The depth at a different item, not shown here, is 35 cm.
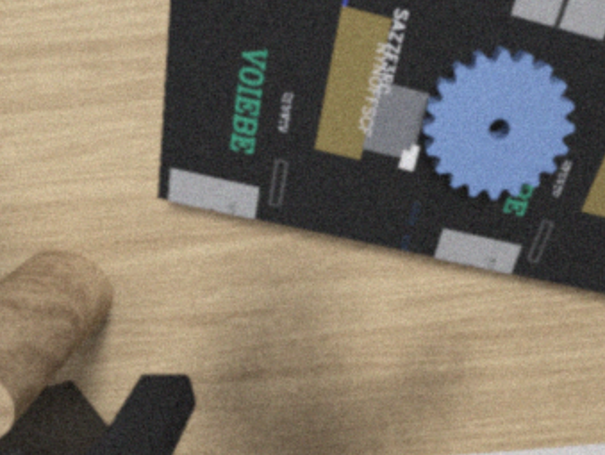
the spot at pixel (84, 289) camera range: 24 cm
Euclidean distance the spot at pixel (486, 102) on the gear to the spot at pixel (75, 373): 24 cm
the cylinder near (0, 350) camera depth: 20 cm
